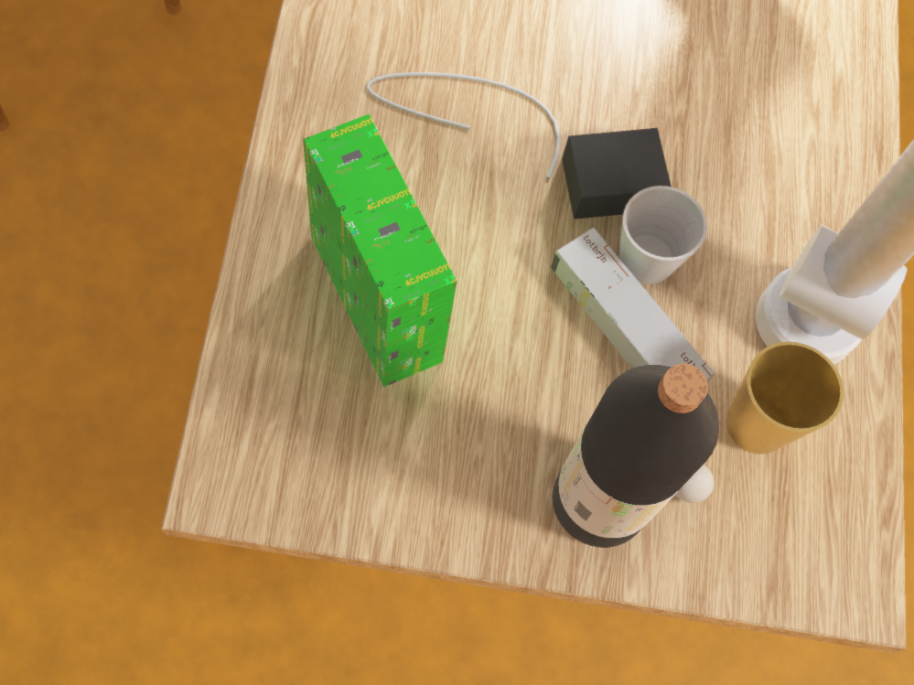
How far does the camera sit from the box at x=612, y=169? ~117.3 cm.
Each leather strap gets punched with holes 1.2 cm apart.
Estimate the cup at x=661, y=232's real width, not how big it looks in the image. ~8.8 cm.
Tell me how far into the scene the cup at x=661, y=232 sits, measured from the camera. ~118.1 cm.
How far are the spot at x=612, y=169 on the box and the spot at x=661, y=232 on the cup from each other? ~7.9 cm.
